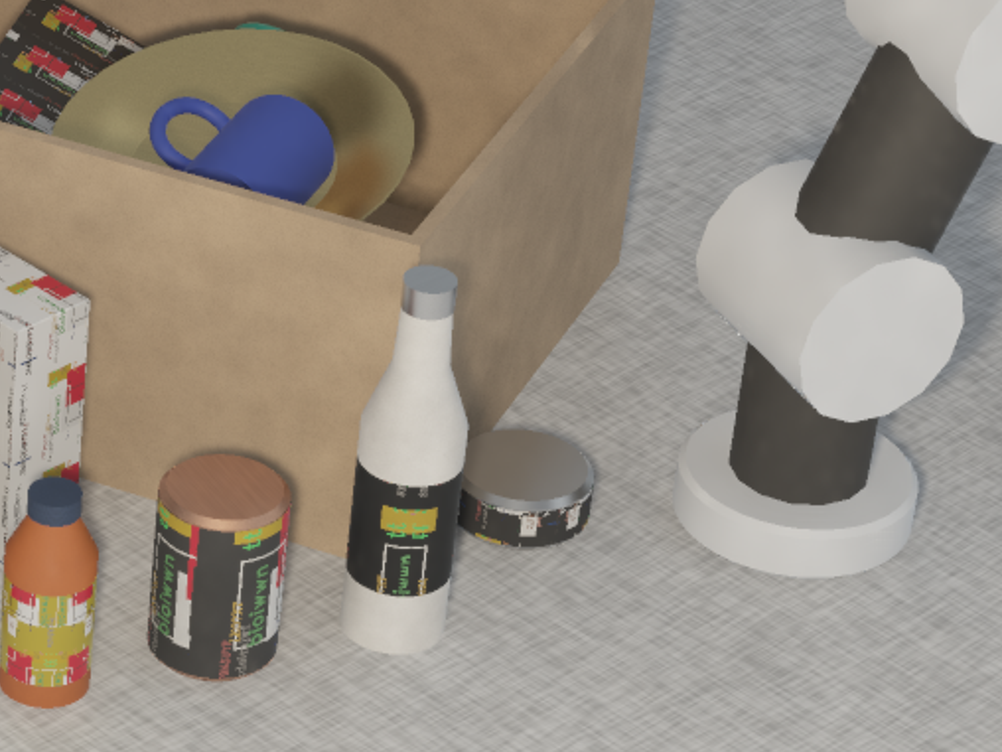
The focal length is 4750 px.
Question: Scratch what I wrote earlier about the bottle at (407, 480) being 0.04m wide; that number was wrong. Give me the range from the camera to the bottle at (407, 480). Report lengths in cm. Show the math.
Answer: True size ≈ 5.9 cm
Edge pixels: (357, 453), (462, 465)
Size in the image = √((462 − 357)² + (465 − 453)²) = 106 px
Distance from the camera = focal length × true size ÷ size in the image = 4750 × 5.9 ÷ 106 = 264.4 cm
